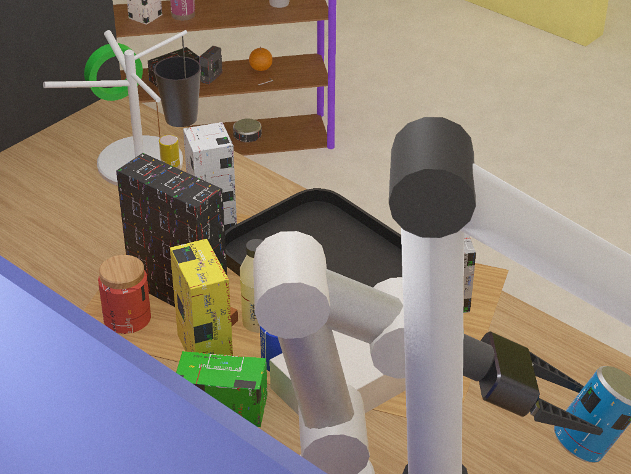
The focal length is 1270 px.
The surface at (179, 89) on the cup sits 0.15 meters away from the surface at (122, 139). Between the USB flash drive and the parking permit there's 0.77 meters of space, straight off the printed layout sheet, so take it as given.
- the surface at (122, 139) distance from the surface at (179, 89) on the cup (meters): 0.15
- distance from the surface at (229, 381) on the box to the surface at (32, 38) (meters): 0.8
